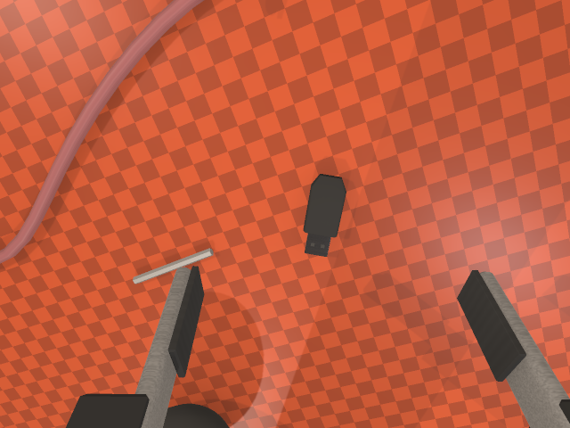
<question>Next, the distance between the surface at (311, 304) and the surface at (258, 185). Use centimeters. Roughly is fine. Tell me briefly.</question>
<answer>It comes to 7 cm.</answer>
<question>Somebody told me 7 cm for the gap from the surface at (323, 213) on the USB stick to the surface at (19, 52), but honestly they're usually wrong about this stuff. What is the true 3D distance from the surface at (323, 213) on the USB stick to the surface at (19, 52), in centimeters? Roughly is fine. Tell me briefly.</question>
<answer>Around 17 cm.</answer>
